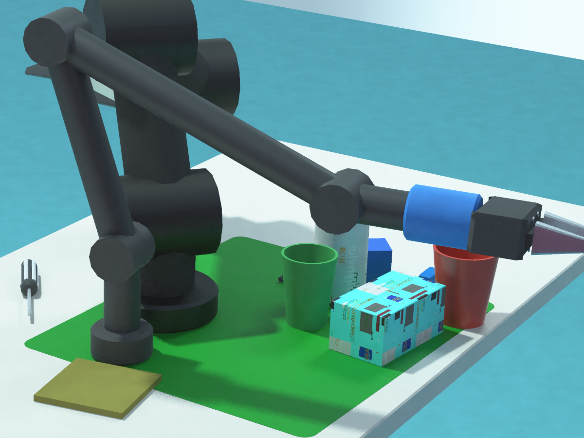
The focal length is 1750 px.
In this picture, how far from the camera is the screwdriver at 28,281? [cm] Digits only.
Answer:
212
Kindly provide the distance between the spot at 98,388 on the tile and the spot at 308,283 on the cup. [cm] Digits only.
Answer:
30
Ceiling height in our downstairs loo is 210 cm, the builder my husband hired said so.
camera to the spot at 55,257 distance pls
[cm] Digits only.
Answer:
225
